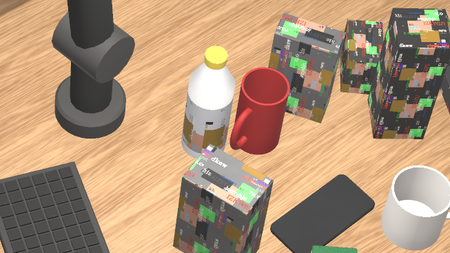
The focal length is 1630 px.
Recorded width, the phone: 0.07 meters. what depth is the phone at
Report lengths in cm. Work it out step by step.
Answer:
Physical size ≈ 7.0 cm, as given
Edge pixels: (308, 197), (337, 235)
Size in pixels = √((337 − 308)² + (235 − 197)²) = 48 px
Depth = focal length × physical size / size in pixels = 1630 × 7.0 / 48 = 237.7 cm
